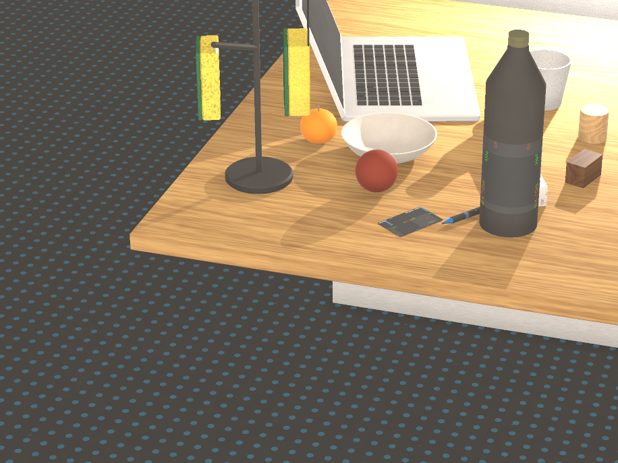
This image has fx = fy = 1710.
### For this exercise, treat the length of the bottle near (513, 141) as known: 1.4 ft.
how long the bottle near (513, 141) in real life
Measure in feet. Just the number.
1.4

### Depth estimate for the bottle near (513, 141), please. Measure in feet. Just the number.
10.9

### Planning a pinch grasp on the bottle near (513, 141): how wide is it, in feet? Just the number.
0.4

